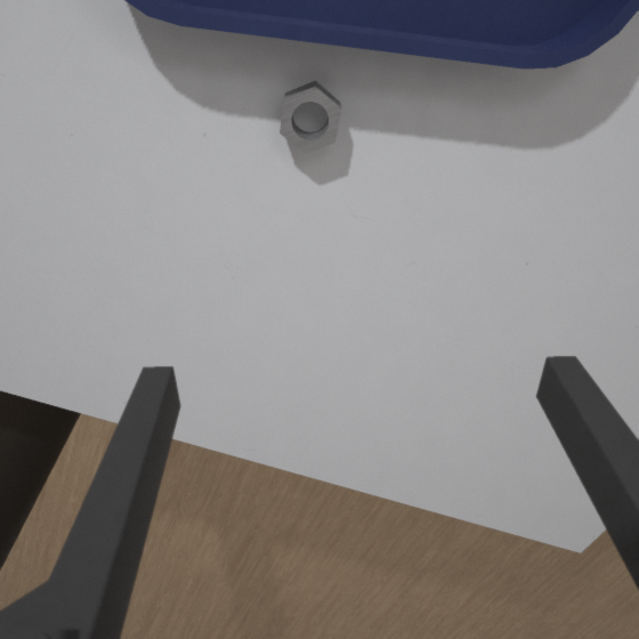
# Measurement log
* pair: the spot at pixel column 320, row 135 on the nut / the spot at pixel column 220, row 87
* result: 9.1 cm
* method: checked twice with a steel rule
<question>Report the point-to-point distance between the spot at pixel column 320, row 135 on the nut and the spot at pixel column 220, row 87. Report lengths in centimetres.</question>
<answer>9.1 cm</answer>
